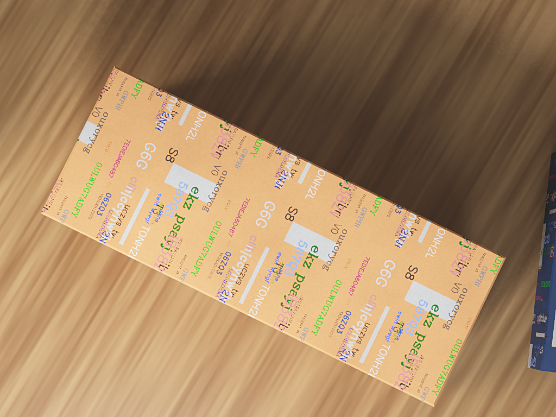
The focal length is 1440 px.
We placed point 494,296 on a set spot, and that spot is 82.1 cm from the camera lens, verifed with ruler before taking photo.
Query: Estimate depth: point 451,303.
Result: 70.2 cm
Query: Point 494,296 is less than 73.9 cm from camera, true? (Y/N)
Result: N
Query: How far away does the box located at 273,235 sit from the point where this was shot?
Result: 70.3 cm
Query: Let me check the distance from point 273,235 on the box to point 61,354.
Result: 18.1 cm
